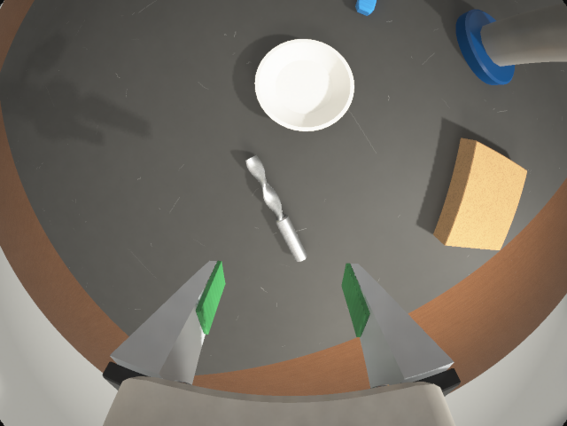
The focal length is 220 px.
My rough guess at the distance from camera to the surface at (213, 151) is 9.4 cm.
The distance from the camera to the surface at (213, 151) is 18.2 cm.
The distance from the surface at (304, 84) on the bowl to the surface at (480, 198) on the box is 20.7 cm.
